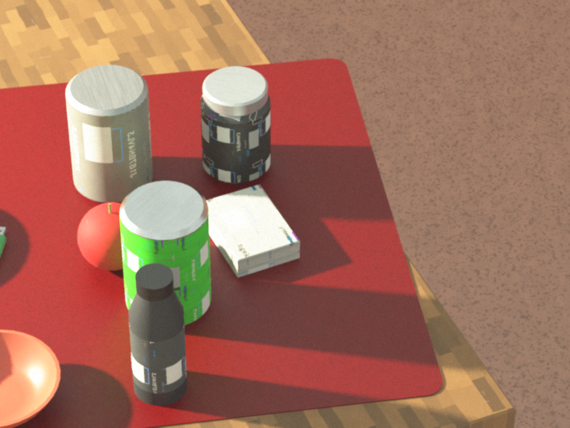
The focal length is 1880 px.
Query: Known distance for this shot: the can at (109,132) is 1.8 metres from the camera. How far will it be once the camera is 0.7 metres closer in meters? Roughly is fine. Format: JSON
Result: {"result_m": 1.1}
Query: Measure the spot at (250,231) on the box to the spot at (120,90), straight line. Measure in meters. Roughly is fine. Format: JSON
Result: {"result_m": 0.2}
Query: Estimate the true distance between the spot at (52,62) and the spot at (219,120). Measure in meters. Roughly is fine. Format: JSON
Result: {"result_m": 0.3}
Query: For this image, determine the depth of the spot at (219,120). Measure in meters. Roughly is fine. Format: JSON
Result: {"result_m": 1.8}
